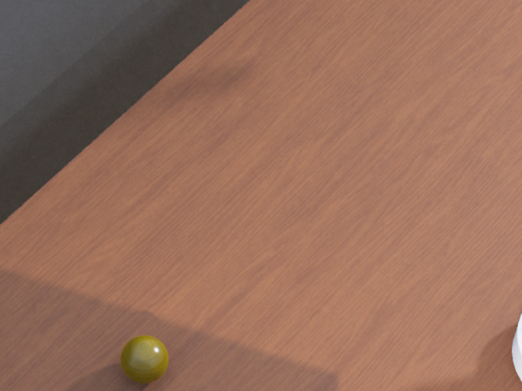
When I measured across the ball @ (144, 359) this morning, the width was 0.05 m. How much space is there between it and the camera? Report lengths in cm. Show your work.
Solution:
Actual size = 5.0 cm (as stated)
Endpoints: (120, 359), (168, 359)
Size in the image = 168 - 120 = 48 px
Focal length ~ 1670 px
Distance = focal length * actual size / size in the image = 1670 * 5.0 / 48 = 174.0 cm
